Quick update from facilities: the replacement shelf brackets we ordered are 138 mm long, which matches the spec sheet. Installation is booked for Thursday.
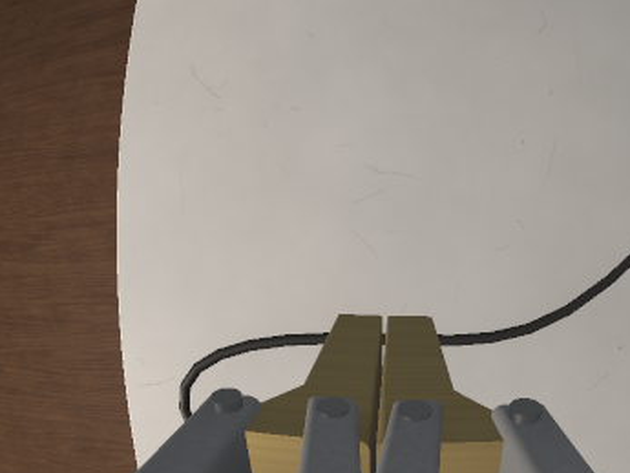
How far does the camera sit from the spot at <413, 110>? Roughly 250 mm
